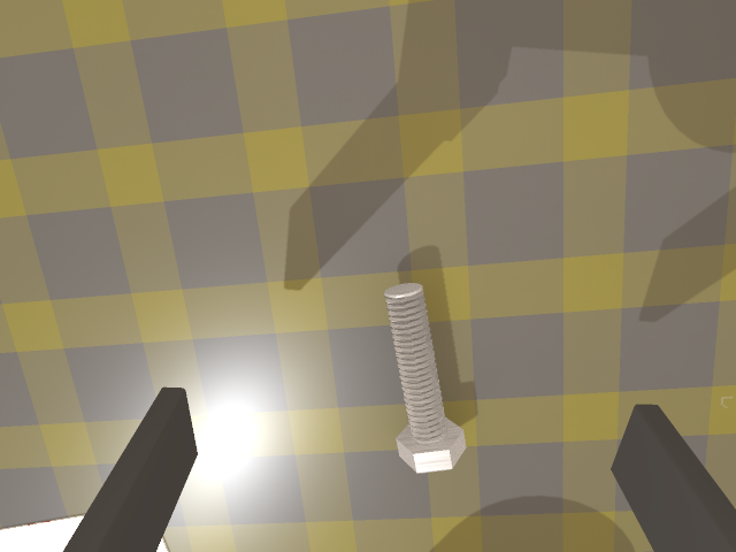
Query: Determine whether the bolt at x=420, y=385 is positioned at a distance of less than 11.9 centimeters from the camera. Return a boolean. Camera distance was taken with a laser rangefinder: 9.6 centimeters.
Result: true
